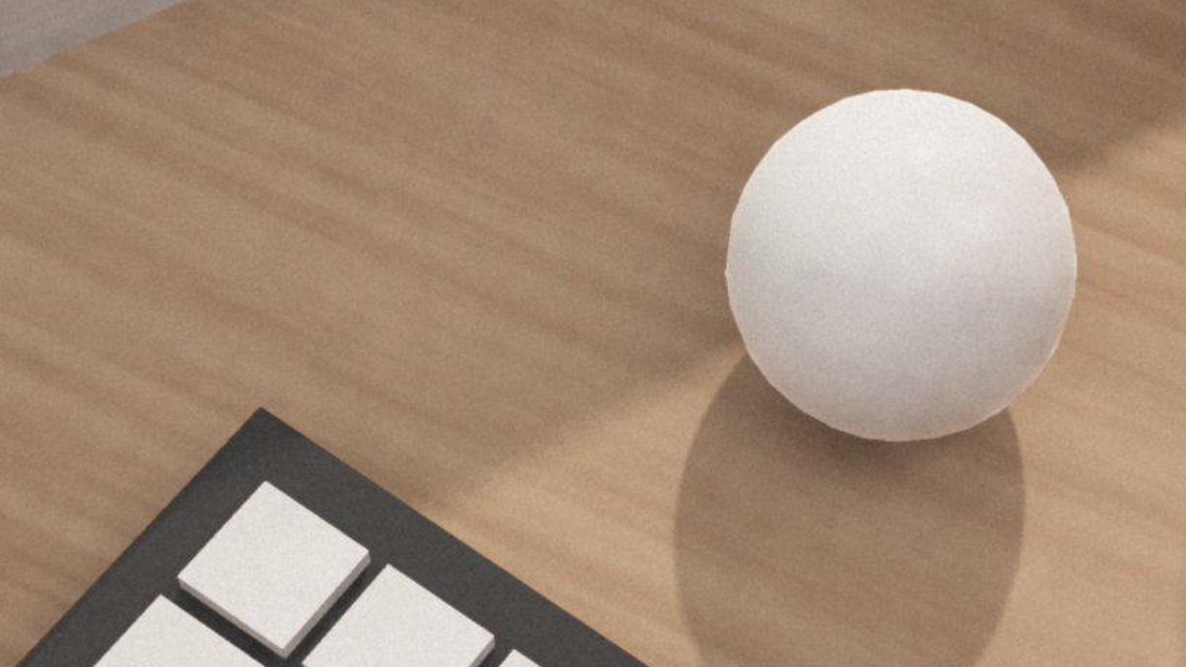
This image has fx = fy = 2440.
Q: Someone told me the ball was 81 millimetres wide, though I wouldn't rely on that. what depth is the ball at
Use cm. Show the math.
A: Real size ≈ 4.4 cm
Opposite edges: (727, 266), (1075, 266)
Apparent size = 1075 − 727 = 348 px
Distance from the camera = focal length × real size ÷ apparent size = 2440 × 4.4 ÷ 348 = 30.9 cm
